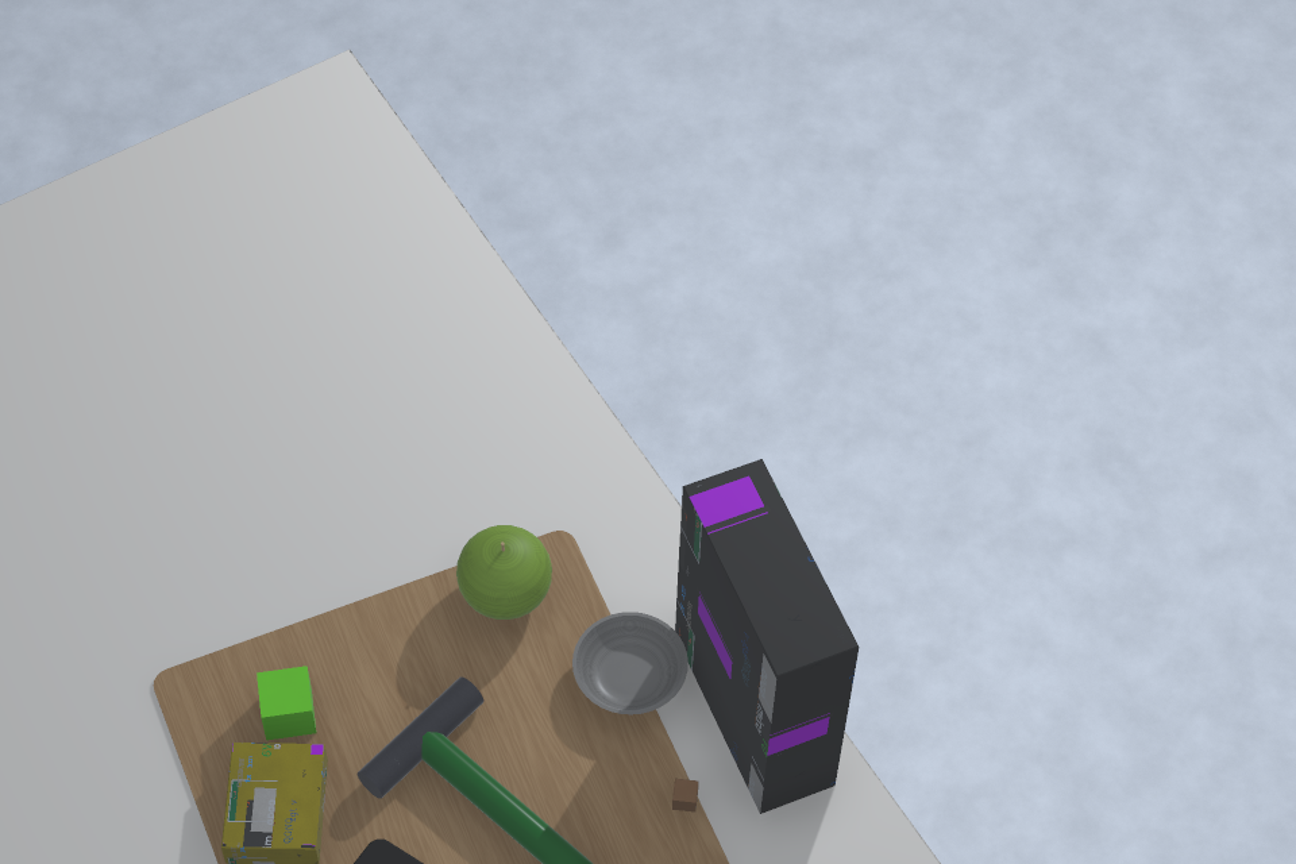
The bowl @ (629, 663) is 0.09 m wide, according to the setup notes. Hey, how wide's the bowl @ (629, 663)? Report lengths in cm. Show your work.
True size ≈ 9.0 cm (your figure)
There's nothing to calculate: the width is 9.0 cm.
